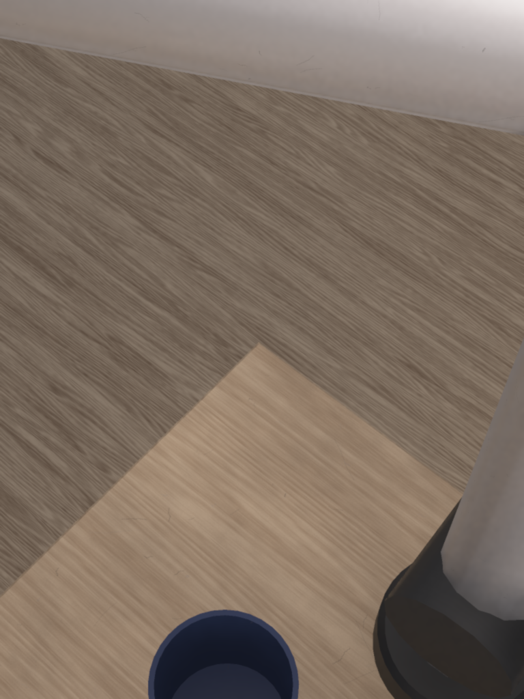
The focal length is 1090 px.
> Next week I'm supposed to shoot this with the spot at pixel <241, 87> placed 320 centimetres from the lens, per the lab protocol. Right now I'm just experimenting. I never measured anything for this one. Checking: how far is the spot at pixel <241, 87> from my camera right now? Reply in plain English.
It's roughly 212.2 centimetres from the lens.
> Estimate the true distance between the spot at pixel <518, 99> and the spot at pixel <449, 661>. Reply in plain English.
My estimate is 37.3 centimetres.
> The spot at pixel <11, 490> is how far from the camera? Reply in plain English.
167.4 centimetres.
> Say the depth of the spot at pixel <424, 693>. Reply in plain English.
I'd estimate 60.9 centimetres.
